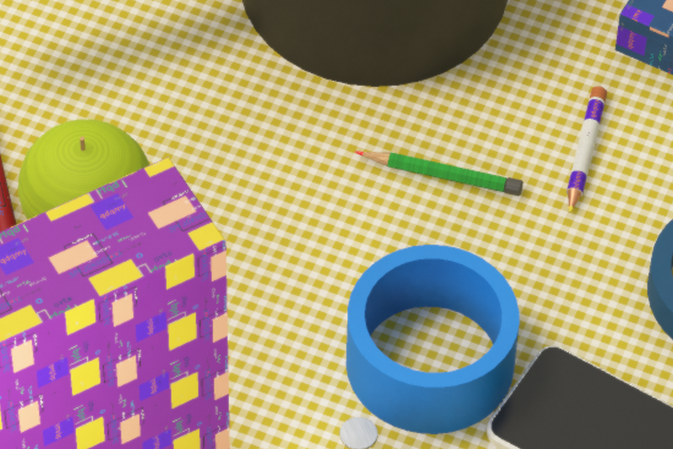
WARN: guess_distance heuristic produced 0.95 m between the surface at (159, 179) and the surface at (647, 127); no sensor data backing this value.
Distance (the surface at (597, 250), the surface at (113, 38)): 0.32 m
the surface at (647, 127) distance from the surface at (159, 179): 0.46 m
